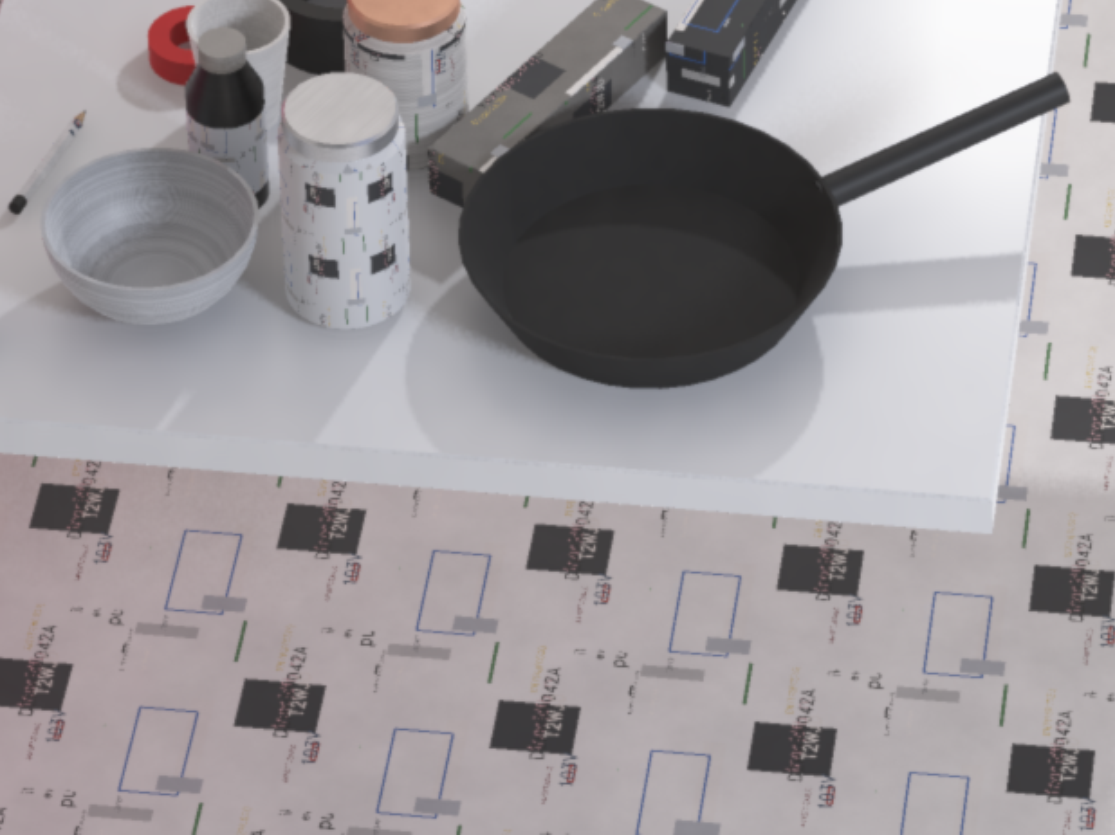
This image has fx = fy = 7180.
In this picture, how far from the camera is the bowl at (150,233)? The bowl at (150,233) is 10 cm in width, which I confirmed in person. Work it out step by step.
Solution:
Physical span = 10.0 cm (given)
Edge pixels: (42, 236), (255, 236)
Span in the image = 255 − 42 = 213 px
Distance = focal length × physical span ÷ span in the image = 7180 × 10.0 ÷ 213 = 337.1 cm
